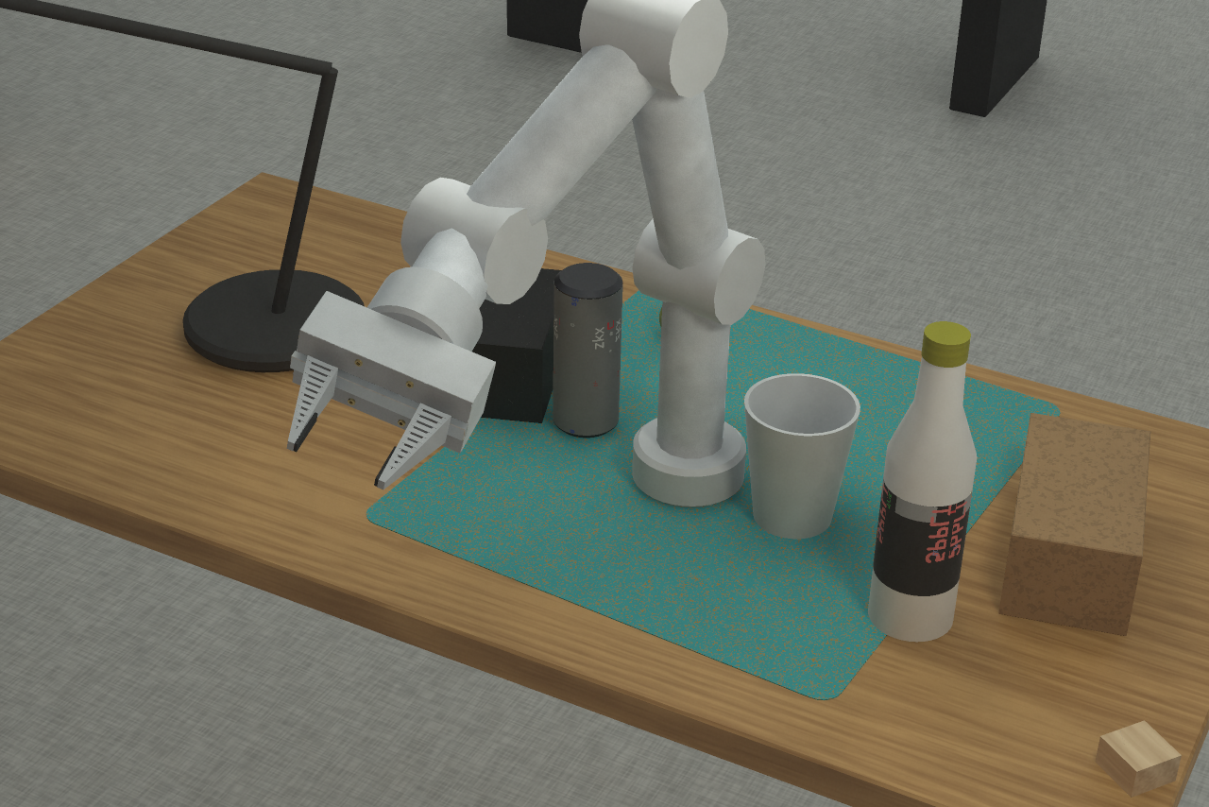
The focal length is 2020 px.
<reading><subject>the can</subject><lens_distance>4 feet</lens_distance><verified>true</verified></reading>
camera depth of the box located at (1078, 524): 4 feet
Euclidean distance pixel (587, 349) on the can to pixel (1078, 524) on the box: 1 foot
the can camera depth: 4 feet
